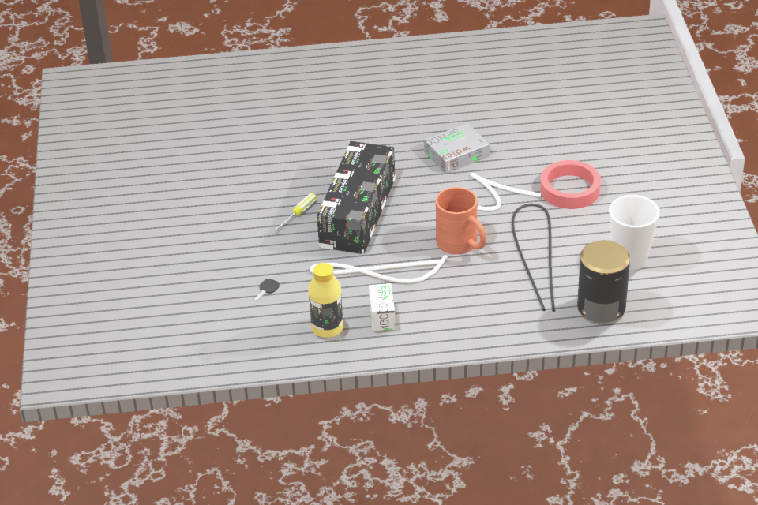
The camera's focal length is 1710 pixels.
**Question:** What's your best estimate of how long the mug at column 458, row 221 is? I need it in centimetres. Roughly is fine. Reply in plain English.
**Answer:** The longest visible dimension of the mug at column 458, row 221 is 11 centimetres.

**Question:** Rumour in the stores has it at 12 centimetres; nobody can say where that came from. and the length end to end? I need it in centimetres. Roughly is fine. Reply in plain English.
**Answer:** The span of the mug at column 458, row 221 along its longest direction is 11 centimetres.

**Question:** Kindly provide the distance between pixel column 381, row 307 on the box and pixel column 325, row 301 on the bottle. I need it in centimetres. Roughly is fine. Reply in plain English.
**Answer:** The vector from pixel column 381, row 307 on the box to pixel column 325, row 301 on the bottle has a length of 9 centimetres.

